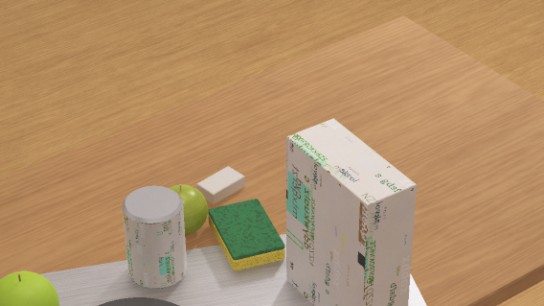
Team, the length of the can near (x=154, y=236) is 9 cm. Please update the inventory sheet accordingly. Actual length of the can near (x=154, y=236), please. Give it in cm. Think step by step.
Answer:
True span = 9.0 cm, as given
No estimate is needed, so the answer is 9.0 cm.
